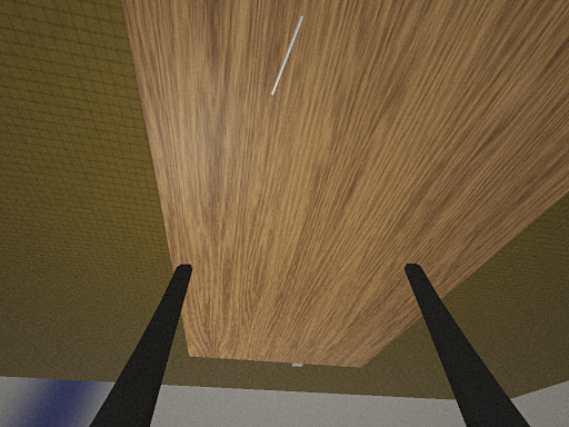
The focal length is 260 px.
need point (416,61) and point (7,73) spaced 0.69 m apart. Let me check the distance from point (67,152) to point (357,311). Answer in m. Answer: 1.38 m
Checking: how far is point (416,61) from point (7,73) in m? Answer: 1.39 m
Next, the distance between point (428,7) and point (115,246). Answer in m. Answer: 1.87 m
